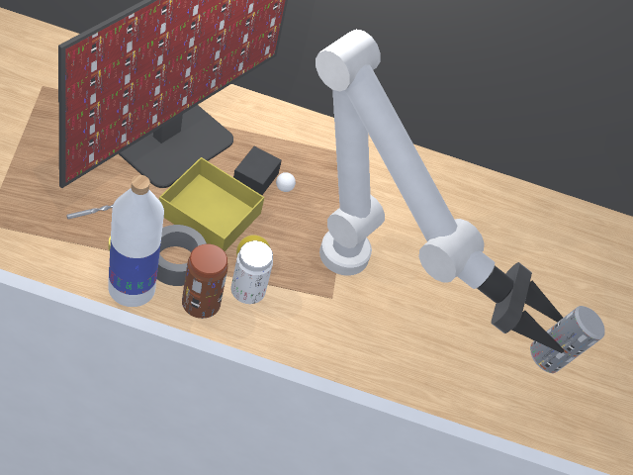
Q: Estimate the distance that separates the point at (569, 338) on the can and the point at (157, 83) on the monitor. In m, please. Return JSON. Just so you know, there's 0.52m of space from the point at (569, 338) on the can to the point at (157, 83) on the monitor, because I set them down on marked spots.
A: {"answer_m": 0.52}
